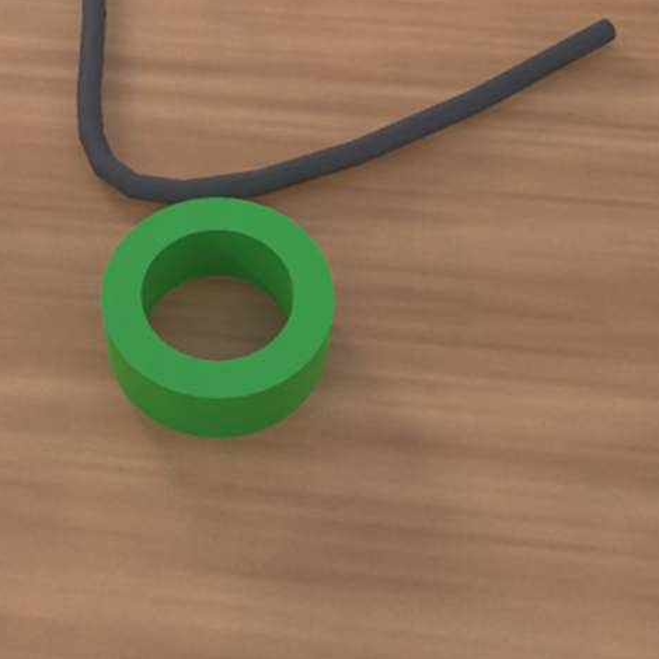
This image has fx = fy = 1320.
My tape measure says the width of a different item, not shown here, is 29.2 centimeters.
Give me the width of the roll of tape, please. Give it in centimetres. 4.7
